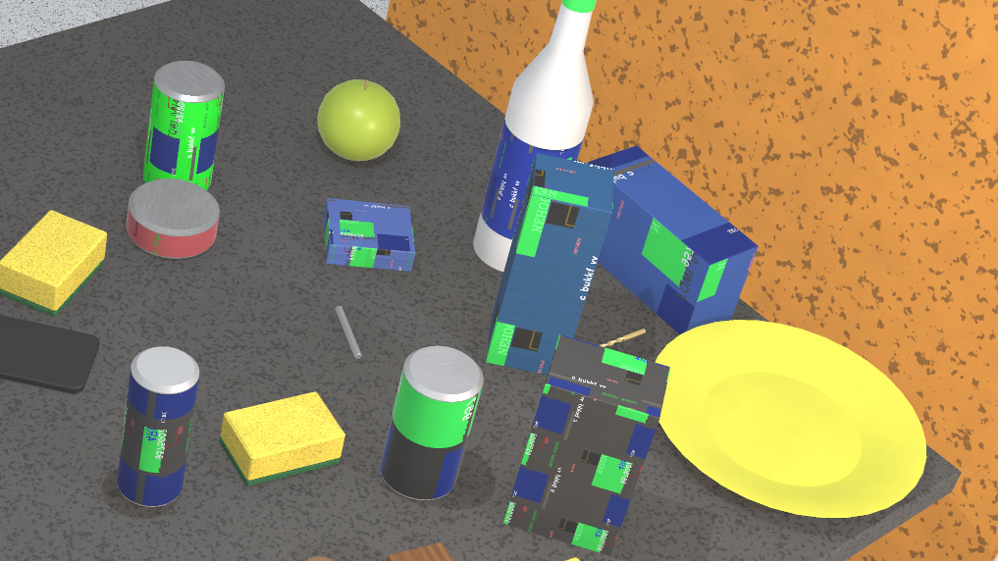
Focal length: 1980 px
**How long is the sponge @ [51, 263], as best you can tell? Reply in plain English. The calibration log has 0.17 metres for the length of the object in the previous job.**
It comes to about 0.1 metres.

